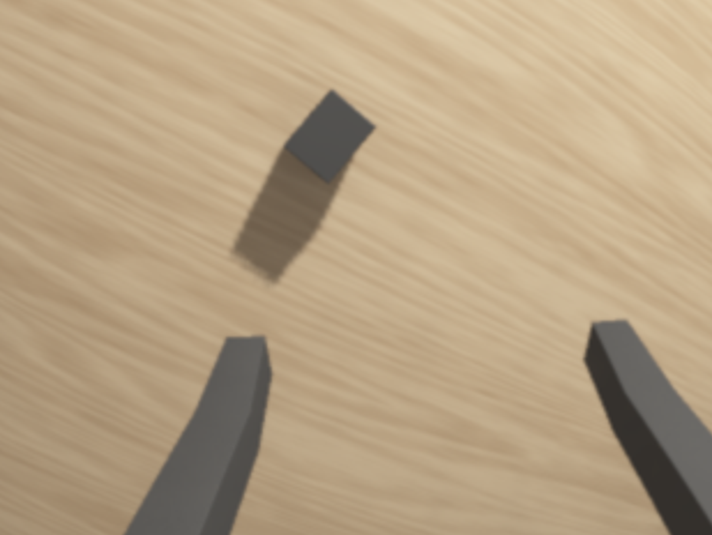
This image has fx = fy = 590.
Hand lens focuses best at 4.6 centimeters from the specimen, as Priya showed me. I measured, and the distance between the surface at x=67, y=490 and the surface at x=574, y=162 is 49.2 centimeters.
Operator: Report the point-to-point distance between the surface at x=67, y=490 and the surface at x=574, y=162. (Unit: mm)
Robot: It comes to 492 mm.
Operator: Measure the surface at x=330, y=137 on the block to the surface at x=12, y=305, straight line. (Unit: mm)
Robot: I get 272 mm.
